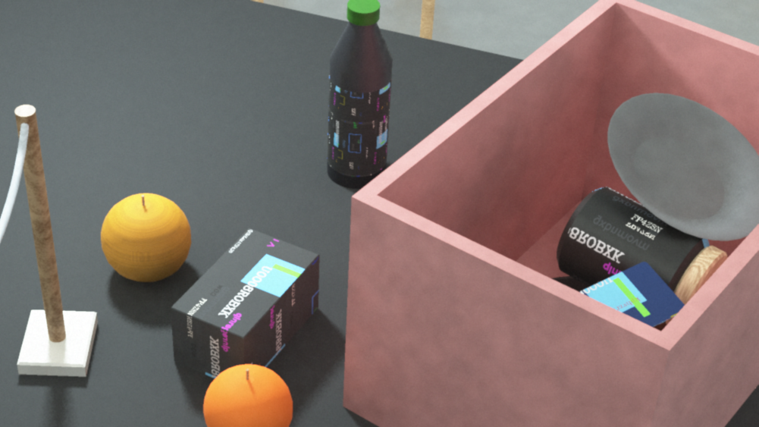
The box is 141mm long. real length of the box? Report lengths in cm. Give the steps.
Real span ≈ 14.1 cm, as given
There's nothing to calculate: the length is 14.1 cm.
